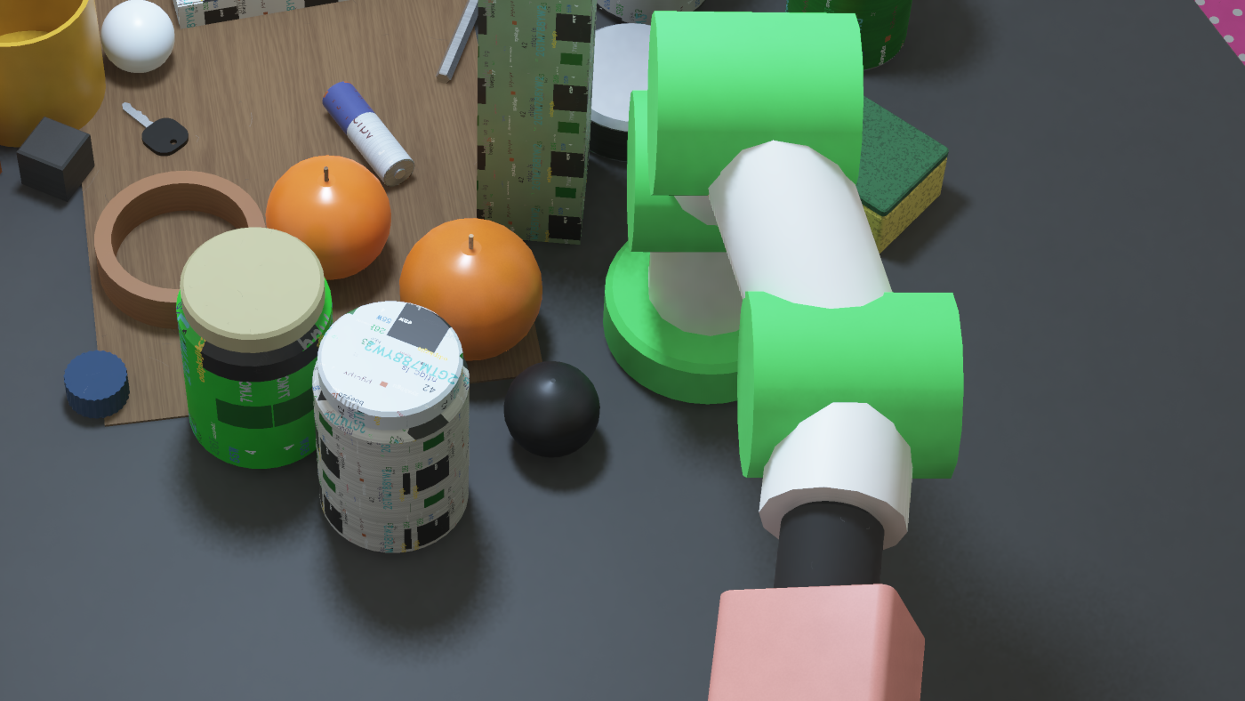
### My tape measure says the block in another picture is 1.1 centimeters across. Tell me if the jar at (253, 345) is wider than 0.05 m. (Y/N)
Y

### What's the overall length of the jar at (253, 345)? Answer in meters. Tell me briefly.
About 0.13 m.

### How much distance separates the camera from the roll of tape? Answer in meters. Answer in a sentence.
The roll of tape sits about 1.73 m away.

